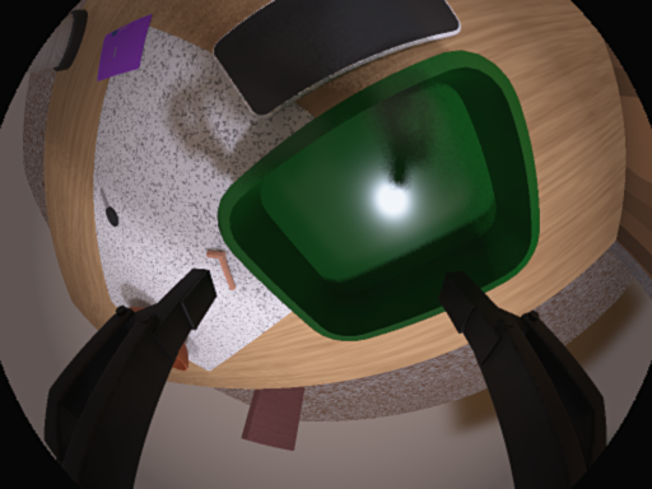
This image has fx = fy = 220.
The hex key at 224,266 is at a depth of 18.2 cm.
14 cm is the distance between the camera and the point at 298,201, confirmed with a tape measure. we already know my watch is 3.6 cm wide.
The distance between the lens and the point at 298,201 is 14 cm.
